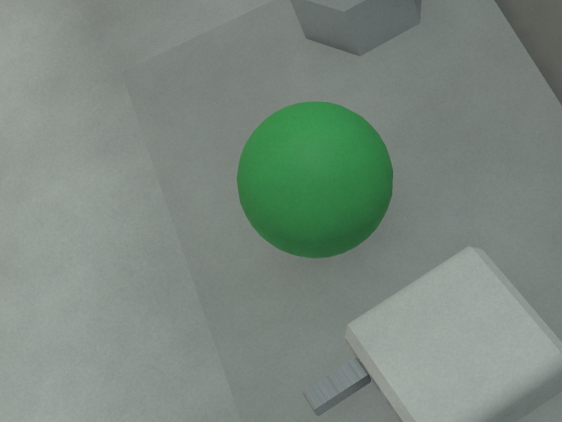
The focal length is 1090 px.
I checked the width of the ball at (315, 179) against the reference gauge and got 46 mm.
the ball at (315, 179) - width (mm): 46
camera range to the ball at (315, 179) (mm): 309
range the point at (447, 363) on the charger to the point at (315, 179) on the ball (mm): 64
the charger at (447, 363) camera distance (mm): 291
